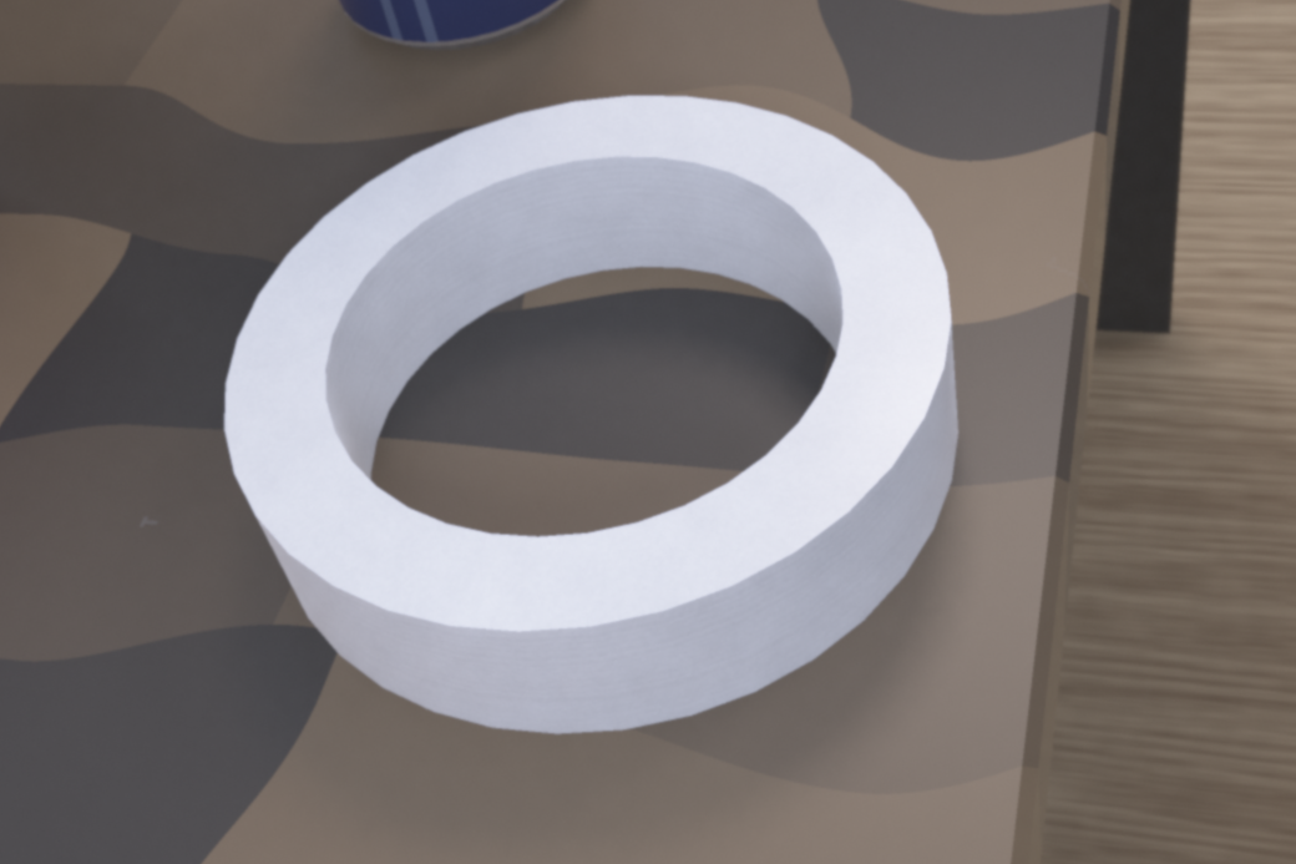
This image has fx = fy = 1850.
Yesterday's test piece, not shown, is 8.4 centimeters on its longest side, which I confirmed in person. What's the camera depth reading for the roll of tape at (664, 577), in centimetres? 23.5 centimeters
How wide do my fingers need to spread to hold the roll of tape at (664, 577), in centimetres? 10 centimeters
